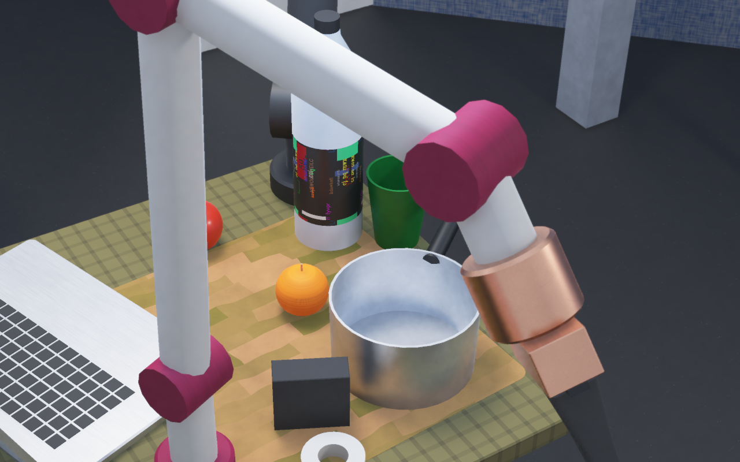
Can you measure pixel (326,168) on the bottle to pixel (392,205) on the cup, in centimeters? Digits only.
9.5
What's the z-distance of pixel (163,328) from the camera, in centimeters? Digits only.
114.5
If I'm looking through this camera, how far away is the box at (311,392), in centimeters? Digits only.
132
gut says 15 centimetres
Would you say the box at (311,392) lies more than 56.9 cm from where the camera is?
Yes
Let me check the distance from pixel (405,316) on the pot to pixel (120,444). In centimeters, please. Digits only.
37.5
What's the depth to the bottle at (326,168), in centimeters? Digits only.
152.3
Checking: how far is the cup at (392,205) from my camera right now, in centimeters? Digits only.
154.5
